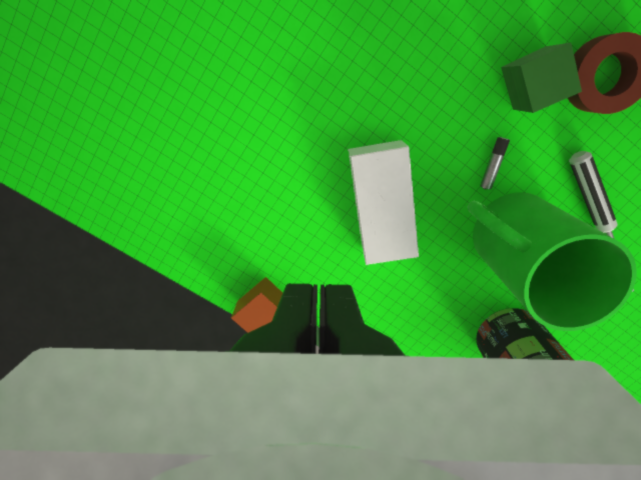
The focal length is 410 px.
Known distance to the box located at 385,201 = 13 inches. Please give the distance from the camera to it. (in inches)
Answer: The camera is 13 inches from the box located at 385,201.
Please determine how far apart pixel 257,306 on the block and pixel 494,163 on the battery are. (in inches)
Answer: Straight line: 9.5 inches.
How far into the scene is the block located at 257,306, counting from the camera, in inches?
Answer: That's 14.7 inches.
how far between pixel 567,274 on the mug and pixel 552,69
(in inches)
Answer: I get 6.4 inches.
